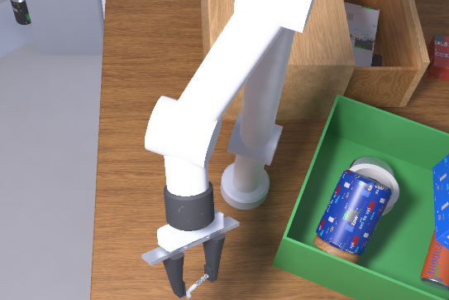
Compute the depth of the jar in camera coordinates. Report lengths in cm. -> Close to 105 cm.
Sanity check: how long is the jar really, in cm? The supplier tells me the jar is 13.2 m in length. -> About 13.2 cm, going by the photo. Is 13.2 m a typo?
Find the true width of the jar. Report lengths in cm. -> Around 8.2 cm, I'd say.
